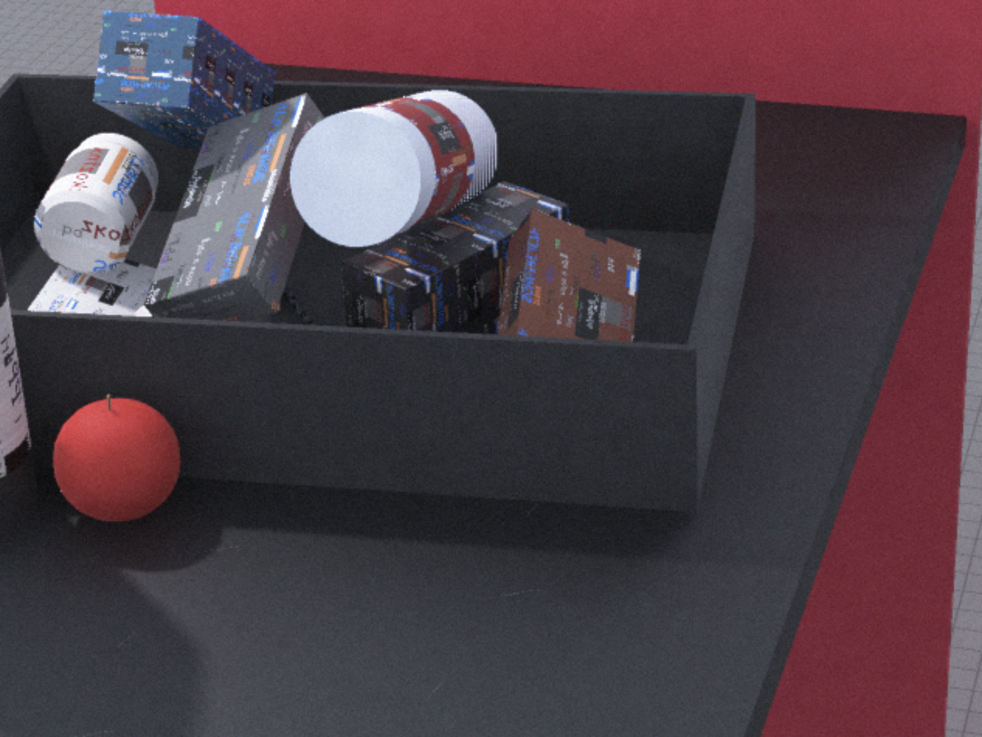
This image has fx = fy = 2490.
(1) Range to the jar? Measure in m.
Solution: 1.8
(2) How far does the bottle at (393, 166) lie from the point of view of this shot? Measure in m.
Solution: 1.61
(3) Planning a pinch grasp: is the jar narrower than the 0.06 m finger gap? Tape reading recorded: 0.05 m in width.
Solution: Yes
